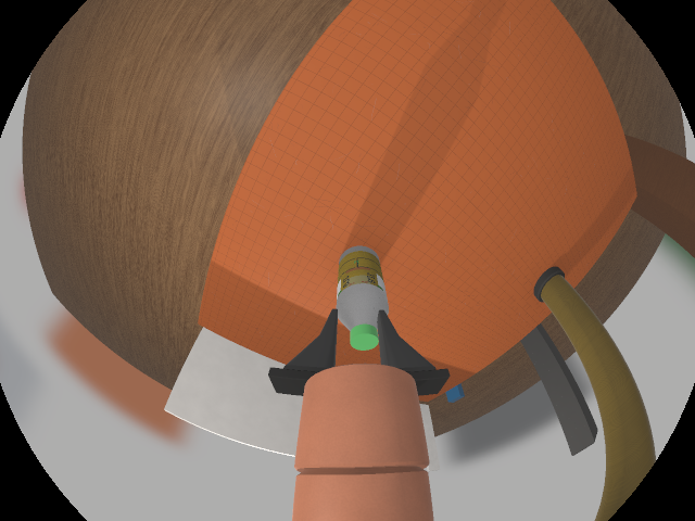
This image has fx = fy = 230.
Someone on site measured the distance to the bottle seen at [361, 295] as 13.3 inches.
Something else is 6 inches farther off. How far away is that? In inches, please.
19.3 inches
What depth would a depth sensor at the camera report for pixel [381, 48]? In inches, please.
10.1 inches
